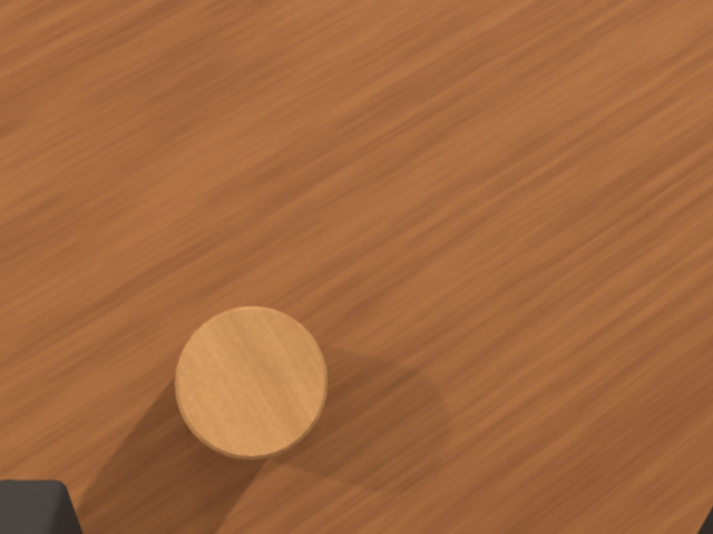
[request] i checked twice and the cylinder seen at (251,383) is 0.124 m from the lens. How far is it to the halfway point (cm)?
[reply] 6.2cm
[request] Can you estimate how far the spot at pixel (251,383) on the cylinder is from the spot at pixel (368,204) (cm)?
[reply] 5.6cm
